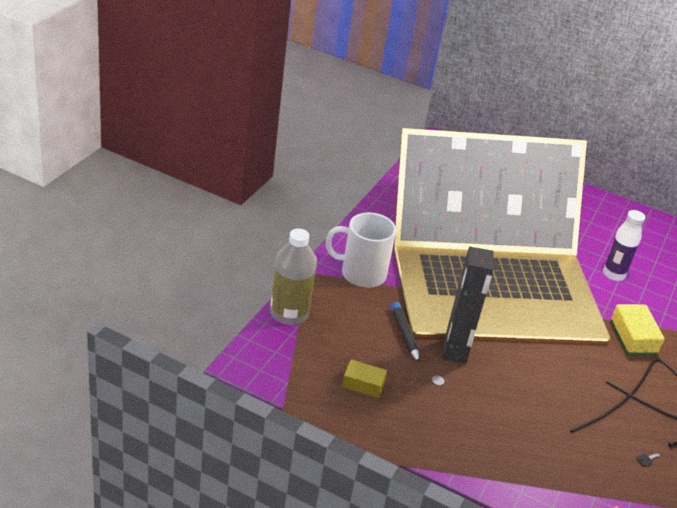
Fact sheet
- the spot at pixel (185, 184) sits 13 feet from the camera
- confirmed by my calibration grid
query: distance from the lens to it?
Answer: 13 feet
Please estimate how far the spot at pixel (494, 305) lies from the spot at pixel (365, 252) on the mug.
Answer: 1.1 feet
